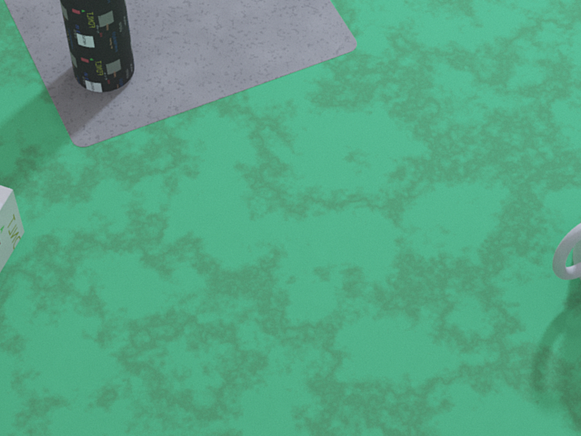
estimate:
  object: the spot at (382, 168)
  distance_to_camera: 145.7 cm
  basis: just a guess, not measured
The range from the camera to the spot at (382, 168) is 123.7 cm.
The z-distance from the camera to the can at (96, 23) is 120.6 cm.
